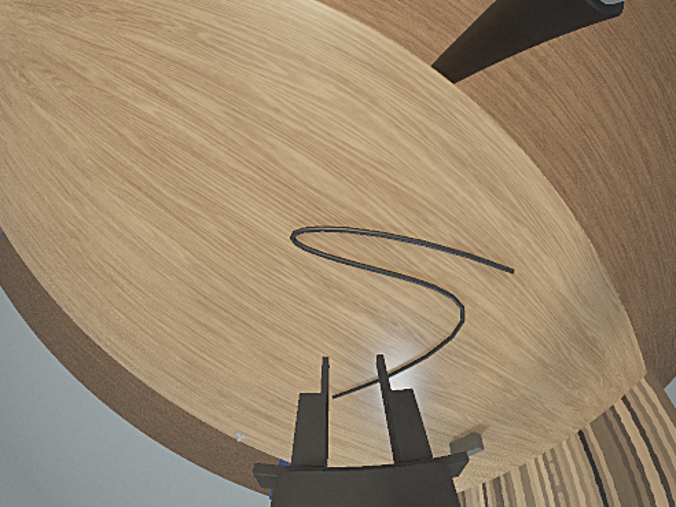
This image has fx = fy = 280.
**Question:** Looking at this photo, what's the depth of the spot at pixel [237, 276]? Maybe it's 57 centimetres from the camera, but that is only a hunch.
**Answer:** approximately 27.7 centimetres

